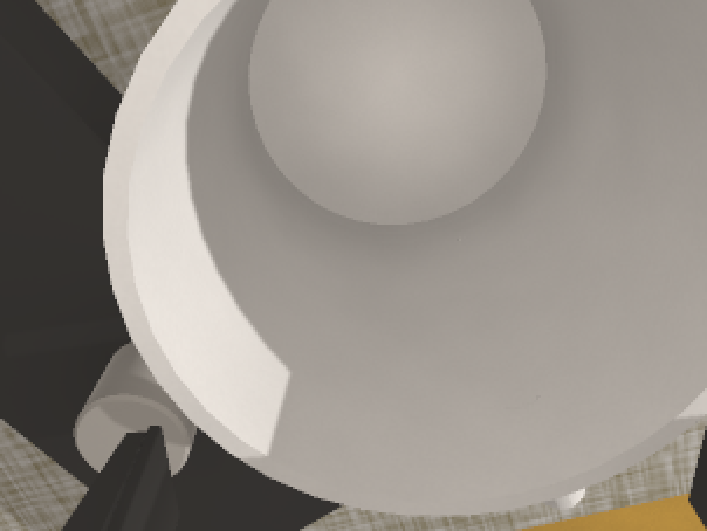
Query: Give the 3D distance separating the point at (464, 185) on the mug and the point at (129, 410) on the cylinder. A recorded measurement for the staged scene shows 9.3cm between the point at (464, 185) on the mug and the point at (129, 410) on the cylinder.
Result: 9.3cm
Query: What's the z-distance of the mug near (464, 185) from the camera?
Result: 16.1cm
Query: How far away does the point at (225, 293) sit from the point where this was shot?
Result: 9.7cm
